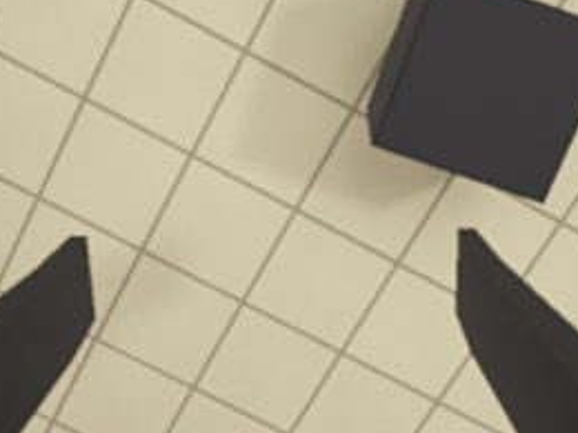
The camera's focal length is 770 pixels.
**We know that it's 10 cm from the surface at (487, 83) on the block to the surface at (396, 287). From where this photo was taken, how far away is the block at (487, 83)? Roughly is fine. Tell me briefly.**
20 cm.

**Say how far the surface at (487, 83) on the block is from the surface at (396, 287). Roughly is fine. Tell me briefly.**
10 cm

